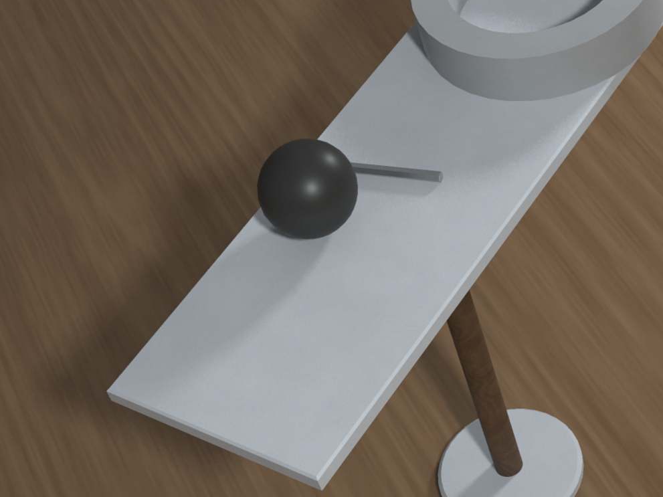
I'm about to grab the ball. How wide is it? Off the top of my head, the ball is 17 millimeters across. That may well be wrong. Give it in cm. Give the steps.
Depth ≈ 72.2 cm
Edge pixels: (271, 153), (342, 224)
Apparent size = √((342 − 271)² + (224 − 153)²) = 100 px
Focal length ≈ 1850 px
Actual size = depth × apparent size ÷ focal length = 72.2 × 100 ÷ 1850 = 3.9 cm
